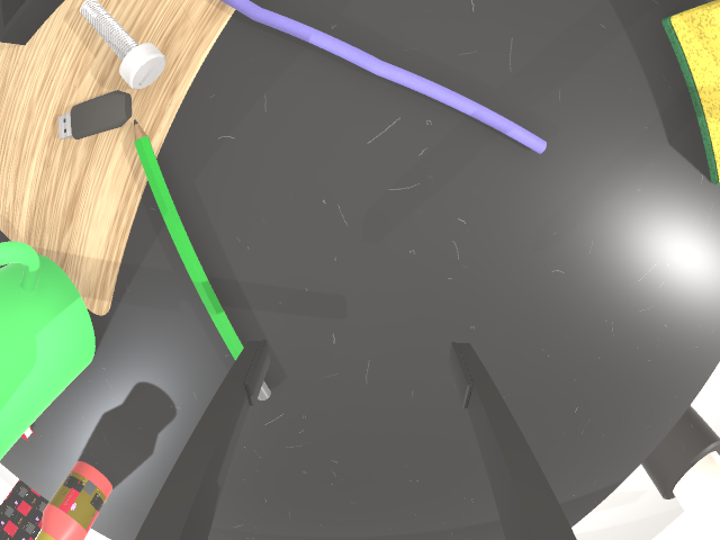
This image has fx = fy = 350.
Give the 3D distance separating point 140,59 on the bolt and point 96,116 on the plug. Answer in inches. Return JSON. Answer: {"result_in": 1.6}
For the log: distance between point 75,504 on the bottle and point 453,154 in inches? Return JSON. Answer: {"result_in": 15}
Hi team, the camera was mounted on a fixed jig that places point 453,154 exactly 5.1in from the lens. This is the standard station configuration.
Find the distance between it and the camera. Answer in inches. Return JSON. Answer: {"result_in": 5.1}
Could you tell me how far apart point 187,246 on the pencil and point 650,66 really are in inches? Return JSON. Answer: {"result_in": 9.3}
